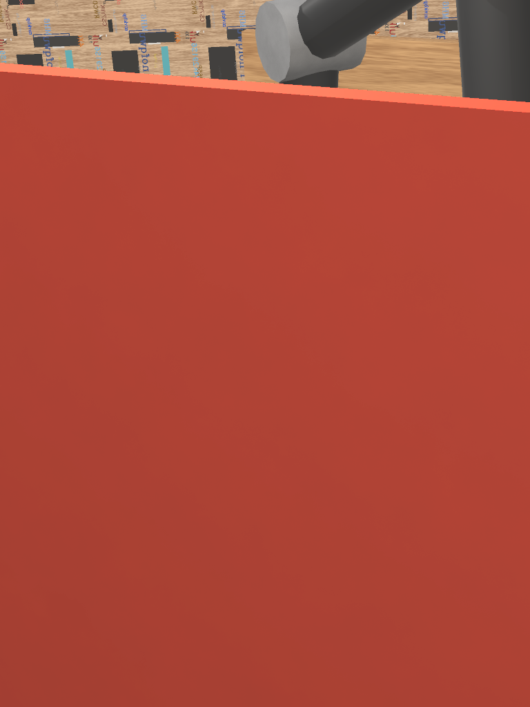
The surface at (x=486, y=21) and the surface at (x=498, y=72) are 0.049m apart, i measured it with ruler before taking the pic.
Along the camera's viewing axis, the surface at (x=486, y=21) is 1.208m out.
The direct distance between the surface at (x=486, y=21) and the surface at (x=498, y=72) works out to 0.049m.
